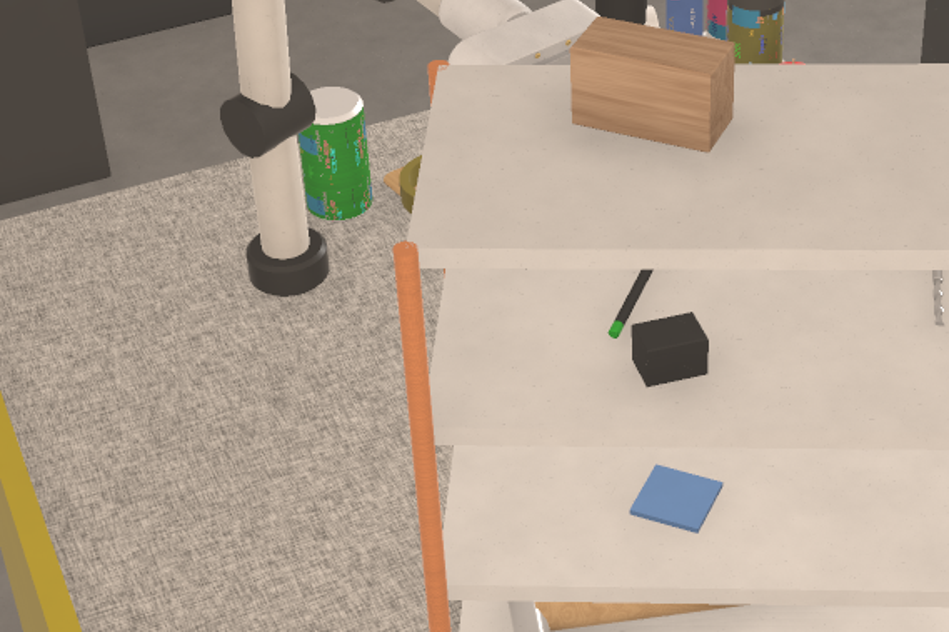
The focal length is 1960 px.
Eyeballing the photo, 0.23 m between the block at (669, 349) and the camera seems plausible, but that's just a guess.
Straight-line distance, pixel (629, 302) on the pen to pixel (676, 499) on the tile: 0.15 m.
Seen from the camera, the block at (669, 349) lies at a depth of 1.25 m.
